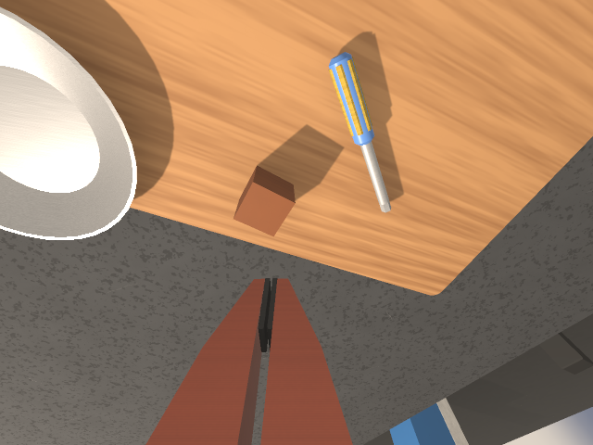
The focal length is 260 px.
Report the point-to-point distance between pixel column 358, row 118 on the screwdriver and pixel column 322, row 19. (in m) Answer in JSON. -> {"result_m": 0.067}
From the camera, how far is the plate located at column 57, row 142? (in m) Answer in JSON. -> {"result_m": 0.2}
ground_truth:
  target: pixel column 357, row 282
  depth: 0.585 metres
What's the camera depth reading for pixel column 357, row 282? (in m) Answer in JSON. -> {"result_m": 0.585}
